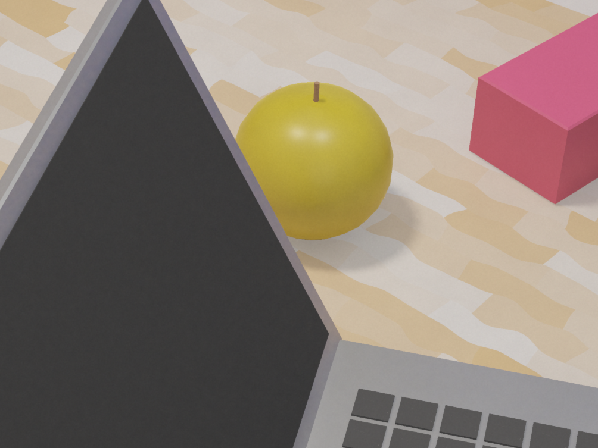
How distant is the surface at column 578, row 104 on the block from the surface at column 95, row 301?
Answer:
About 34.6 cm apart.
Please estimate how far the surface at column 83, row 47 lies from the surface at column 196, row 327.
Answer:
Around 11.5 cm.
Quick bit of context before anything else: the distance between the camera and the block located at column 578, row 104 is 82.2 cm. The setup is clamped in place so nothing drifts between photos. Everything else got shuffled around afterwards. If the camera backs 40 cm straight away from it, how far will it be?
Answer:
That comes to 122.2 cm.
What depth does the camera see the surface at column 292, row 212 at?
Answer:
77.2 cm from the camera.
